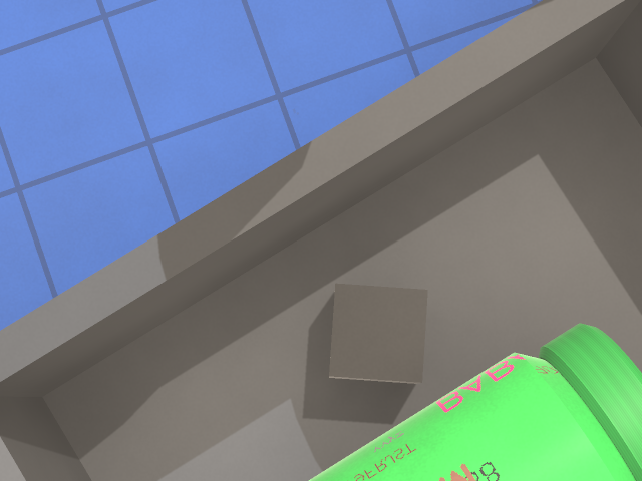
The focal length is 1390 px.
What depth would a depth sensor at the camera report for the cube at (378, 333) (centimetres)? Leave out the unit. 35.9
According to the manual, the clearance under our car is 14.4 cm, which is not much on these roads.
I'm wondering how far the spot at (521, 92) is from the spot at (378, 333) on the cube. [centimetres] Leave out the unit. 7.4
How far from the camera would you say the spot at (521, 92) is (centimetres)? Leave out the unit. 36.7
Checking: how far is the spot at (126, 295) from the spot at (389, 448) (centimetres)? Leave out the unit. 7.5
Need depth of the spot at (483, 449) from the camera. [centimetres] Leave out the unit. 32.3
